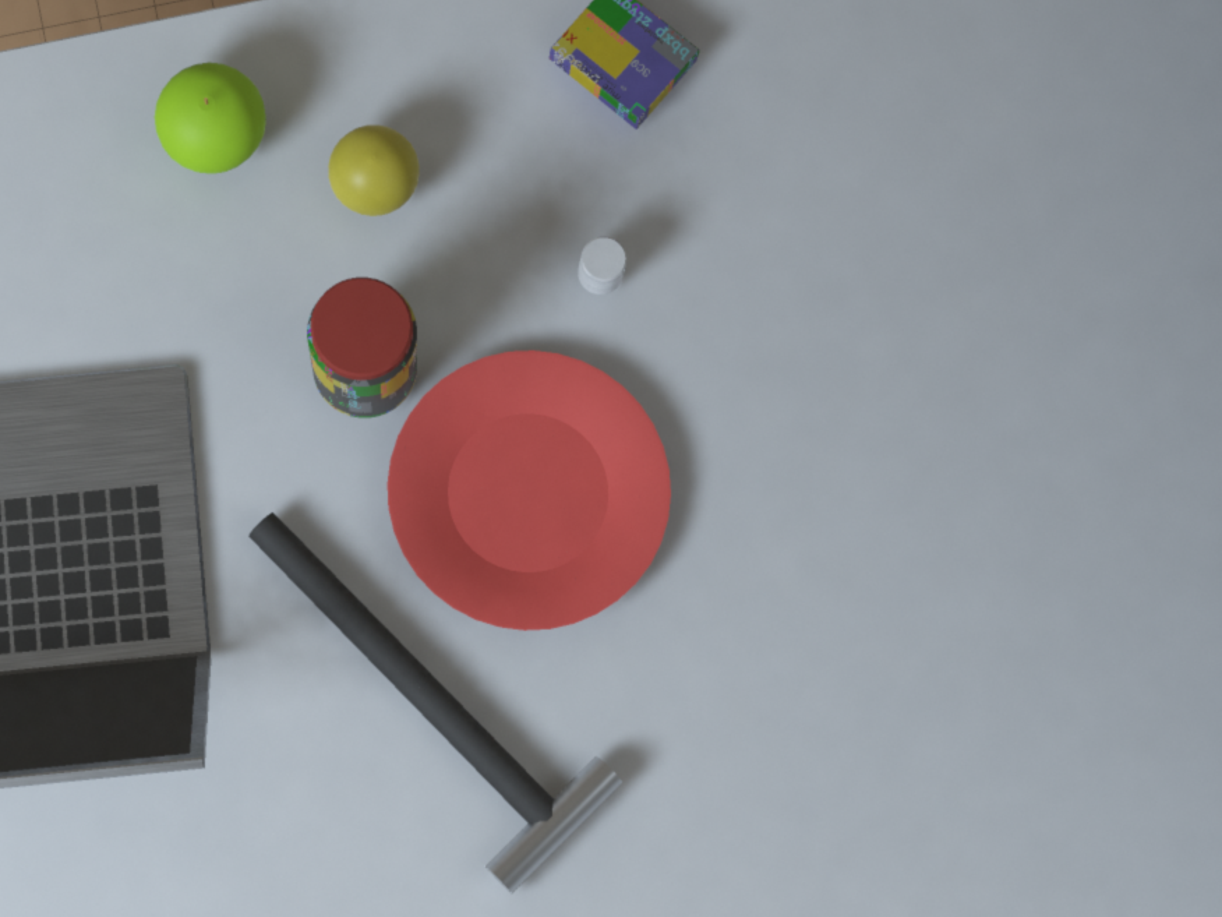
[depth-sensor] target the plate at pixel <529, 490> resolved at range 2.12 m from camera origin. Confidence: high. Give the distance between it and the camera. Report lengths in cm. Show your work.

Depth = 212.0 cm, as given
There's nothing to calculate: the depth is 212.0 cm.
